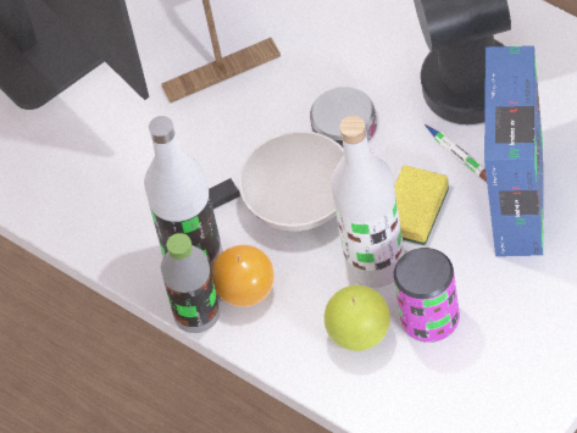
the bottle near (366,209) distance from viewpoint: 13.1 feet
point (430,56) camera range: 14.1 feet
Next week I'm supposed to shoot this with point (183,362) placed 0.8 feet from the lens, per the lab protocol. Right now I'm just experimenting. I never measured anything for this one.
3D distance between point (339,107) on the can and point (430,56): 0.5 feet
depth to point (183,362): 17.1 feet
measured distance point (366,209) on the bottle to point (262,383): 0.9 feet
